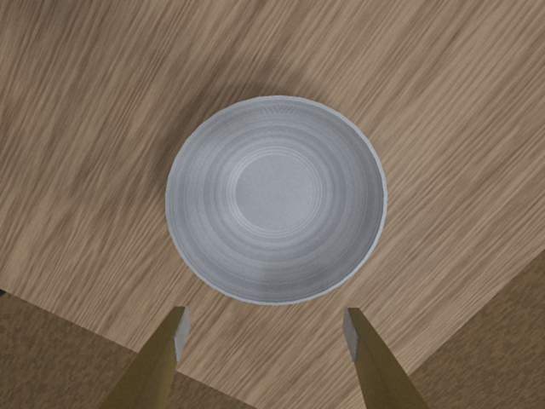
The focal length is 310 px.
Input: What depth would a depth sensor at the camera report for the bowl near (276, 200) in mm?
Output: about 311 millimetres
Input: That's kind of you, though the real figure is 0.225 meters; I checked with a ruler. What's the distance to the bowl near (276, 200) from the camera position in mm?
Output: 225 millimetres
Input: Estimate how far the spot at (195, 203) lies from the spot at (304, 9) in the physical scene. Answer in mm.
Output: about 139 millimetres
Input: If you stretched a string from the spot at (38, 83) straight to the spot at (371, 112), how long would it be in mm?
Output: about 218 millimetres
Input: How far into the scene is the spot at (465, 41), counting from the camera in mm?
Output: about 198 millimetres
